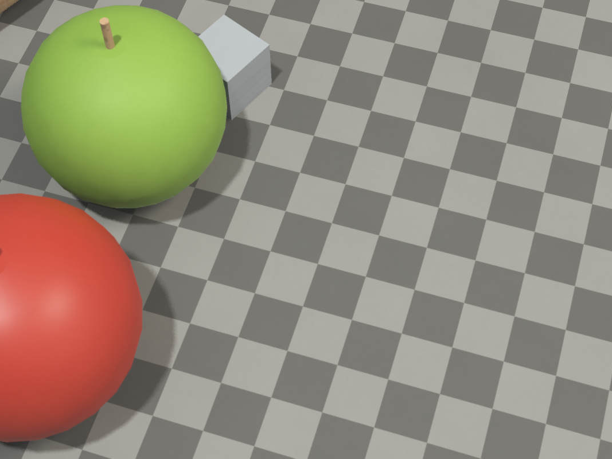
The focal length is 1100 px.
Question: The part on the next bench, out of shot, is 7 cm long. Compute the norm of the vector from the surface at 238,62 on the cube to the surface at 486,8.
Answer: 9.4 cm.

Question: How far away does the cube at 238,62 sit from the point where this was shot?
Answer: 34.6 cm.

